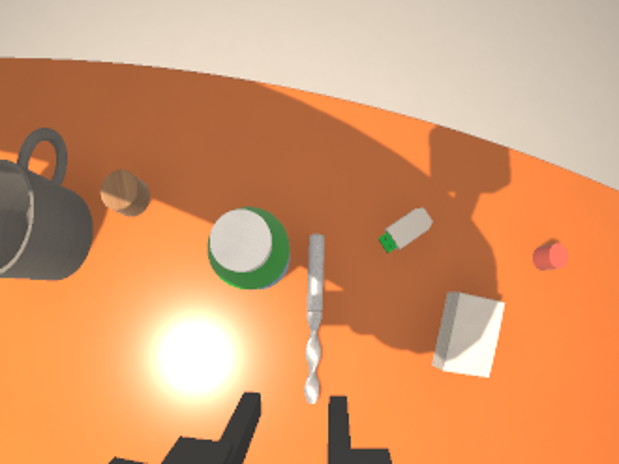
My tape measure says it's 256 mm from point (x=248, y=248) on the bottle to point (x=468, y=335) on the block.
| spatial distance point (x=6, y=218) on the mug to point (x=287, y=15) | 1396 mm. |
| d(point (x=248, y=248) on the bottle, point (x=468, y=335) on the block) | 256 mm. |
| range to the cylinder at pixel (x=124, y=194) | 381 mm. |
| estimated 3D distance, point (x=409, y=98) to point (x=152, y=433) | 1381 mm. |
